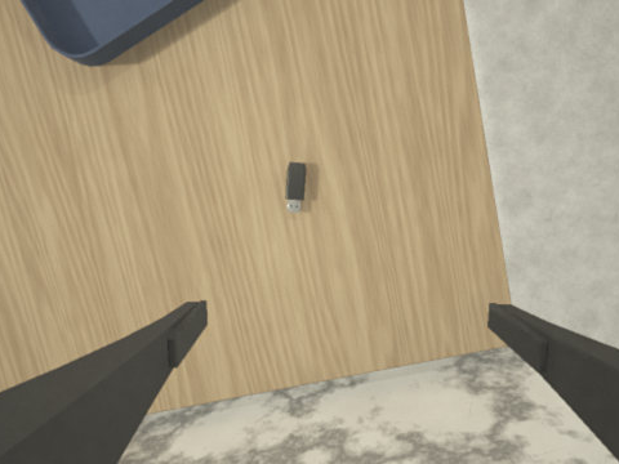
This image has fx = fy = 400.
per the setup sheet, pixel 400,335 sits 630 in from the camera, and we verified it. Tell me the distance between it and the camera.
630 in can't be right. It looks like about 16 in.
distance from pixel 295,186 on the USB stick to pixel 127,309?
8.4 in
